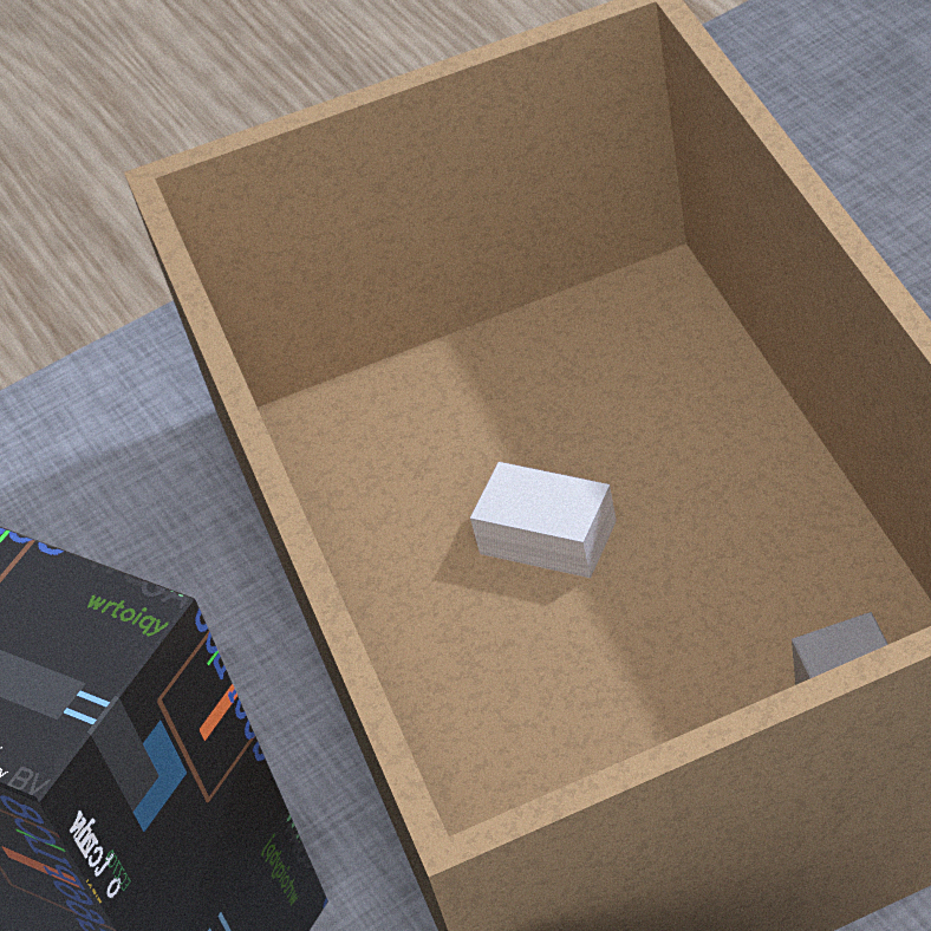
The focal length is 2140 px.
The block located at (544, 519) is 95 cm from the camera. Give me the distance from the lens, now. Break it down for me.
Depth = 95.0 cm, as given
Answer: 95.0 cm
